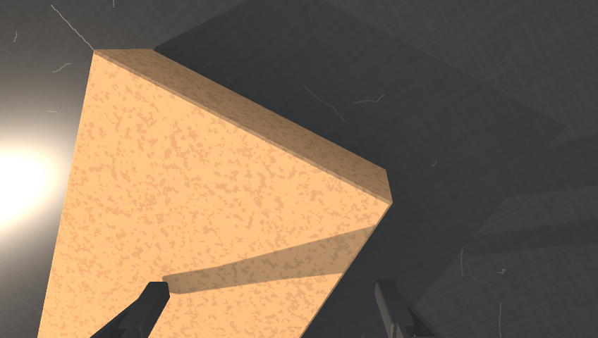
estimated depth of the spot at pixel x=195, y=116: 0.092 meters.
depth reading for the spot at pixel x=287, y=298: 0.109 meters.
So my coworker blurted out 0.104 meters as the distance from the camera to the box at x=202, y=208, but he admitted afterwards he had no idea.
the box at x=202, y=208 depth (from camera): 0.103 meters.
